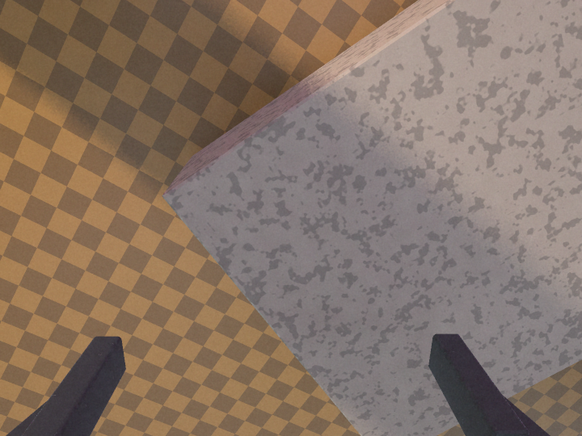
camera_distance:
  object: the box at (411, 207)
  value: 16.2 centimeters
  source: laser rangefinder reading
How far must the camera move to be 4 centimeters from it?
12.2 centimeters
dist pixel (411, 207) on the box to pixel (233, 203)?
~7.3 centimeters
